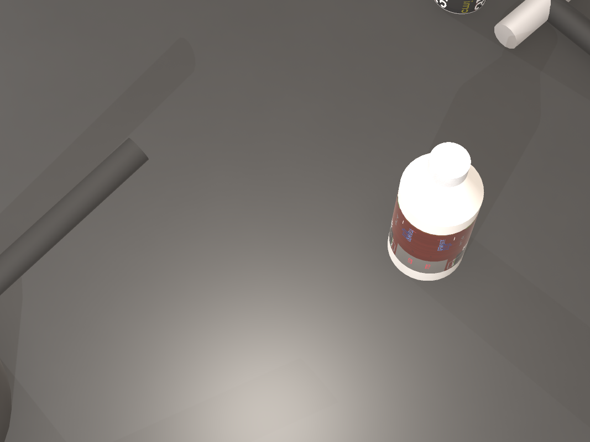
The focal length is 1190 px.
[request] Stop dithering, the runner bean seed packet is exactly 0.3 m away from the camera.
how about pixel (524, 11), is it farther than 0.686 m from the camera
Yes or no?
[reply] yes
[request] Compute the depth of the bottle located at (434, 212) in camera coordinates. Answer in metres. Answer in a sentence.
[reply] The scene depth at the bottle located at (434, 212) is 0.875 m.
